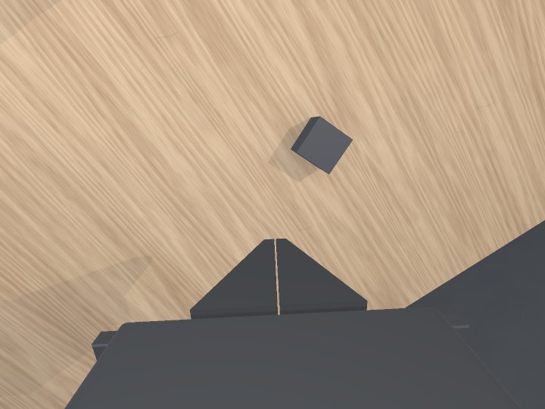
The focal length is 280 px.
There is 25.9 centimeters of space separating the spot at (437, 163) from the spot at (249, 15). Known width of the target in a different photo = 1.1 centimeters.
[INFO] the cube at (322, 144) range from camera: 26.6 centimeters
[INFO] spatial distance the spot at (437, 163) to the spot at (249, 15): 25.9 centimeters
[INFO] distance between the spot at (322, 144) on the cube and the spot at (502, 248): 65.2 centimeters
